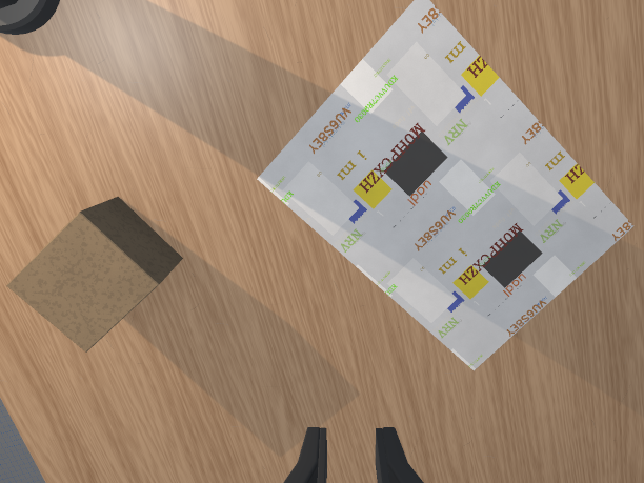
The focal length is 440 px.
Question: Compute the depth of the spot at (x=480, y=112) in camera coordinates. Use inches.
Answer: 15.6

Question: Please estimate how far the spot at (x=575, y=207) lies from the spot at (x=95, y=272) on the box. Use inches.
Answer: 16.9

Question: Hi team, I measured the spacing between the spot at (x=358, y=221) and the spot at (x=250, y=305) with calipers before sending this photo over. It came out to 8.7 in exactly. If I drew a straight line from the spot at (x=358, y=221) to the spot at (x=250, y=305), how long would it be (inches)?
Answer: 8.7

